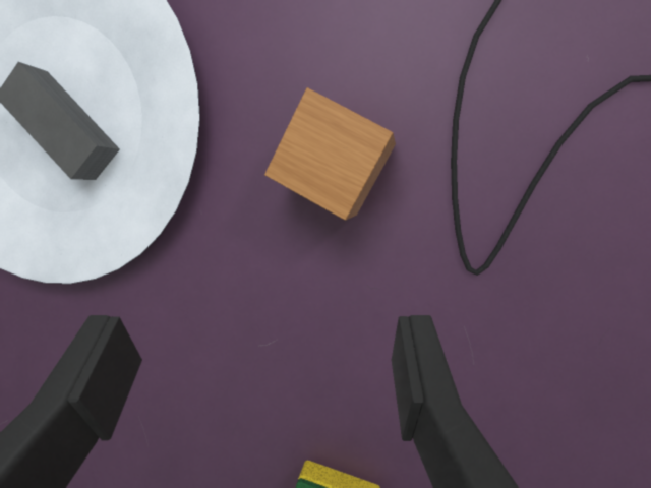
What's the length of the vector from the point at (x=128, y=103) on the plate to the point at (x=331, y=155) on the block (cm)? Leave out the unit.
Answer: 17.3
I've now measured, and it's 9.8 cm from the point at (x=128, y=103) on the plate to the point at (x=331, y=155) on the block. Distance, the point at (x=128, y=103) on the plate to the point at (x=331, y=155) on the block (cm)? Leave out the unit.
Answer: 9.8
